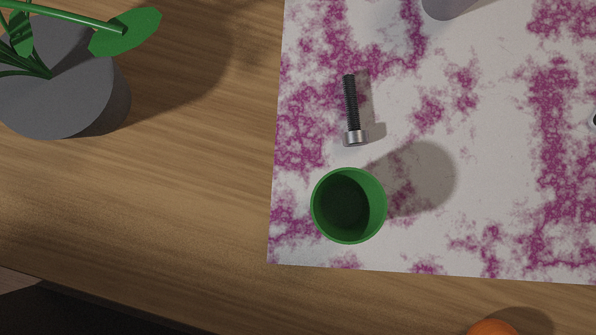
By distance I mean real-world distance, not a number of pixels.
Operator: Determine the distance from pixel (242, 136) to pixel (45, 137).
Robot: About 20.9cm
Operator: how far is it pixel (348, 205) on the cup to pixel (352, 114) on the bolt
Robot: About 10.4cm
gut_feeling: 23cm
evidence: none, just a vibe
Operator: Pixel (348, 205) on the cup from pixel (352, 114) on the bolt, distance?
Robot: About 10.4cm
